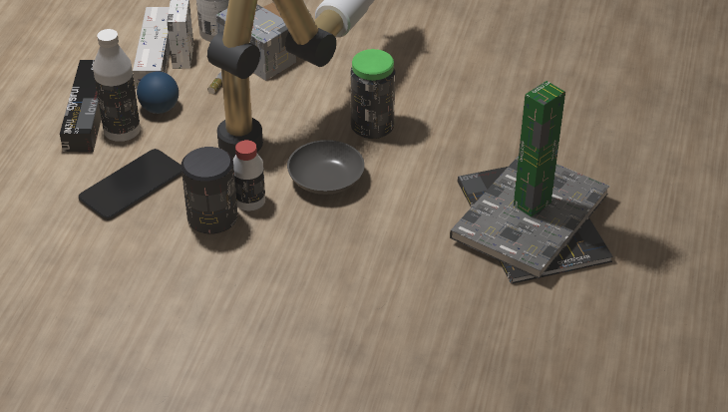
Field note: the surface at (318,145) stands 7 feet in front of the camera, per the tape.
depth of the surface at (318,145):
7 feet.
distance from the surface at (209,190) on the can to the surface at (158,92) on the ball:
1 foot.
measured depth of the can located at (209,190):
6 feet.
